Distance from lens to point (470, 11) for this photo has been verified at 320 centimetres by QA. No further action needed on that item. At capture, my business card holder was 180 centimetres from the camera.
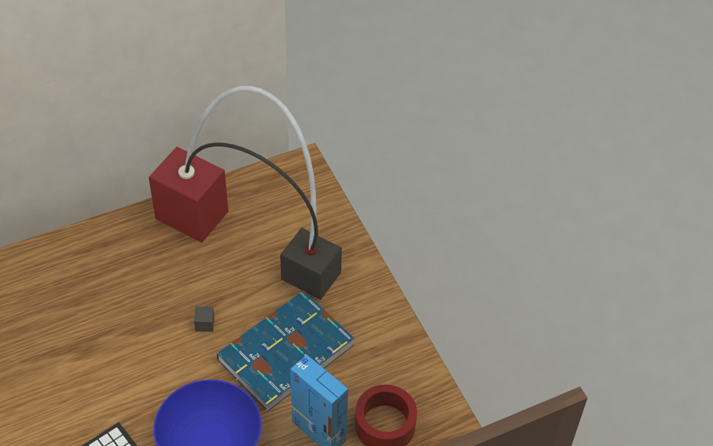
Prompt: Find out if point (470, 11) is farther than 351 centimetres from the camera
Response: No.

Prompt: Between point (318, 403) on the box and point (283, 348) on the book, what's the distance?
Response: 19 centimetres.

